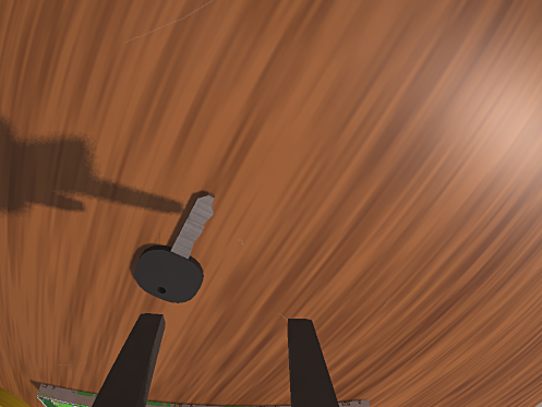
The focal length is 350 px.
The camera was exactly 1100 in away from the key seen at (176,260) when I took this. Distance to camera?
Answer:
1100 in can't be right. It looks like about 5.2 in.
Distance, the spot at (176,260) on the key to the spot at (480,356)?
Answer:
7.7 in.
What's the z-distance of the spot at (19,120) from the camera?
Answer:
4.1 in.
